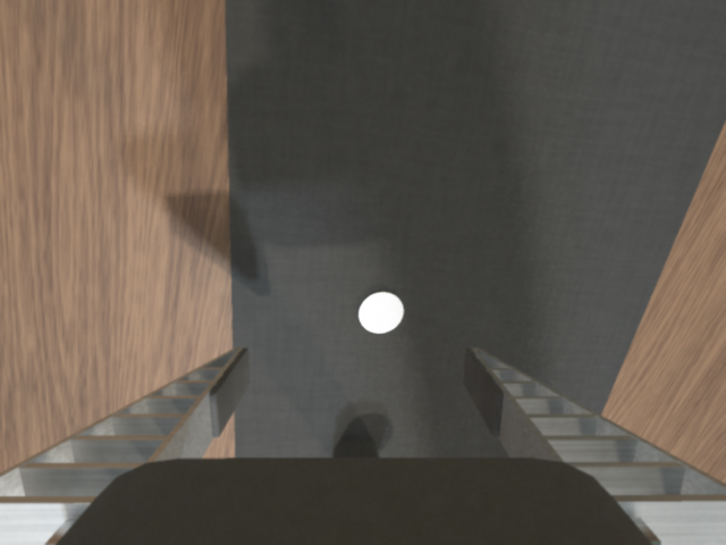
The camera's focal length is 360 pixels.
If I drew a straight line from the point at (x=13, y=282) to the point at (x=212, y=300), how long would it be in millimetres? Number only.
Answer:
85
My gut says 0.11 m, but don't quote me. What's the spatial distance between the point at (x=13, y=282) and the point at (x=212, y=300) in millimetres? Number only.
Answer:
85
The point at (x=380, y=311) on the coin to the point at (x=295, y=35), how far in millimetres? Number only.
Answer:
129
